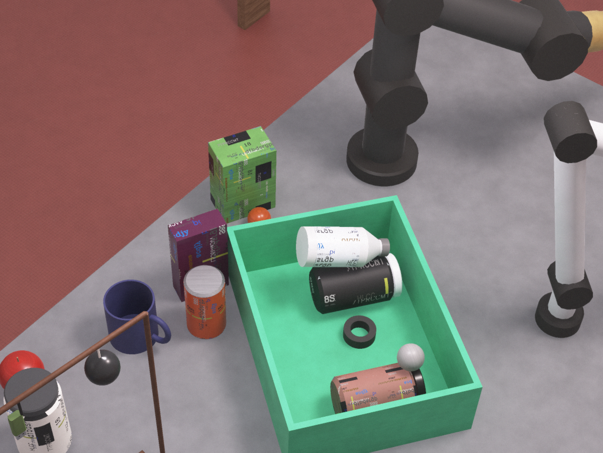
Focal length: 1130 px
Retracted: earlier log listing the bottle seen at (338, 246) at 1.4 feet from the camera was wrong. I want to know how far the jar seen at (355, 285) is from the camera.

6.1 feet

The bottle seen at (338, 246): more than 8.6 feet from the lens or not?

No

